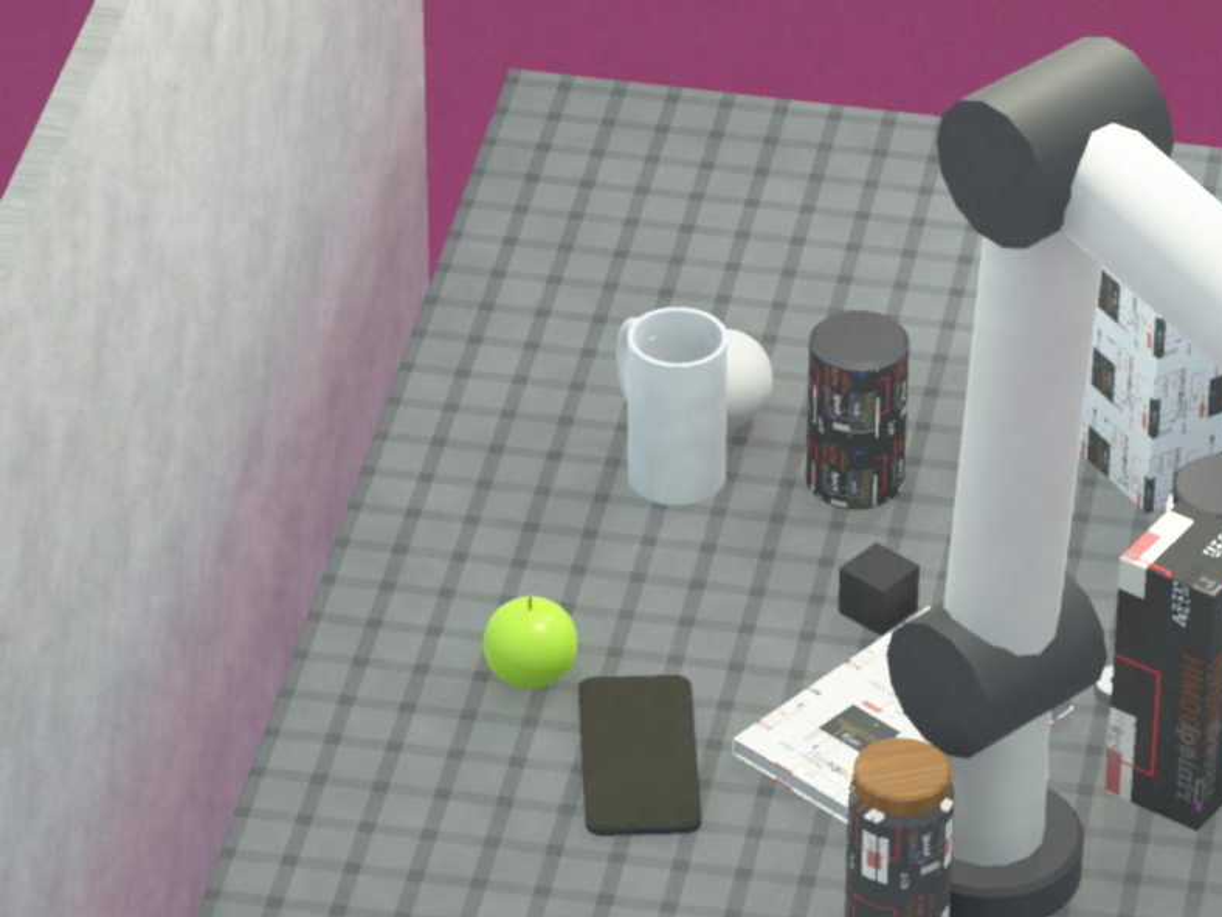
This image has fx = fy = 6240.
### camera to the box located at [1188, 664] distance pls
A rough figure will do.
Around 13 ft.

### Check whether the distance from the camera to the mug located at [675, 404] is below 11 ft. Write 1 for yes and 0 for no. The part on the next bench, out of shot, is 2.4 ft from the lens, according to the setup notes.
0

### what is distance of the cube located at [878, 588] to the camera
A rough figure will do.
Its depth is about 13 ft.

